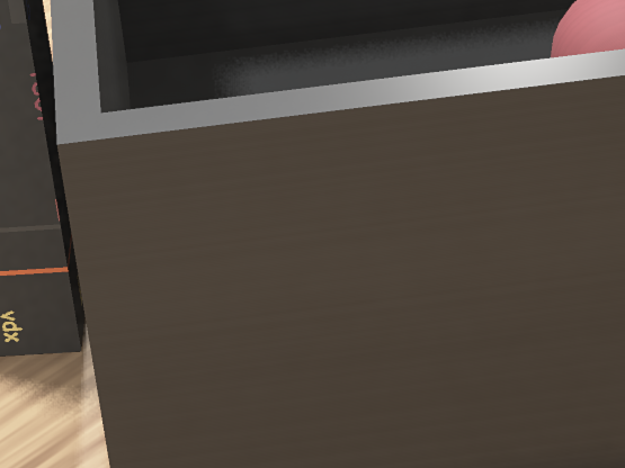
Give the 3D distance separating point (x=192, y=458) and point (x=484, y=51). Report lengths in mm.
297 mm.
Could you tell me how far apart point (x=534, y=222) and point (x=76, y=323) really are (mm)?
216 mm.
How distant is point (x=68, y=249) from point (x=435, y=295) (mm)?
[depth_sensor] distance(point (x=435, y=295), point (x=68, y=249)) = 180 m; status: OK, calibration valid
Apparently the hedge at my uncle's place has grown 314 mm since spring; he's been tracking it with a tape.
I think there's been a mix-up: it looks like 180 mm, not 180 m.
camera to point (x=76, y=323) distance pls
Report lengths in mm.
977 mm.
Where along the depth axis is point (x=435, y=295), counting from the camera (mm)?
829 mm.
